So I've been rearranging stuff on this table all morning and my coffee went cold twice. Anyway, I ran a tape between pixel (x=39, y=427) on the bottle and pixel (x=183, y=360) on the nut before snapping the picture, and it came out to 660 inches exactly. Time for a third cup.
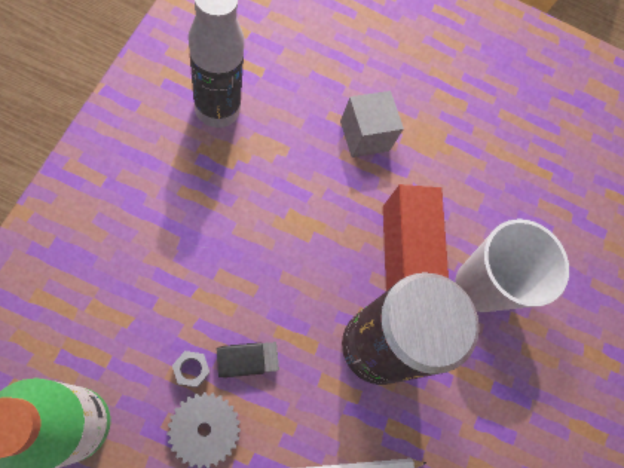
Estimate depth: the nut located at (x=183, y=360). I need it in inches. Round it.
16 inches.
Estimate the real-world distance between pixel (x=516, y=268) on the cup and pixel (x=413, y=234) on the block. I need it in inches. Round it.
Looks like 4 inches.
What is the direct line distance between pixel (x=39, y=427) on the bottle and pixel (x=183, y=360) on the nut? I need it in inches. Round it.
Roughly 5 inches. The 660 inches figure must have the wrong number or unit.
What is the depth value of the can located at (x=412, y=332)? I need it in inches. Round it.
The camera is 13 inches from the can located at (x=412, y=332).
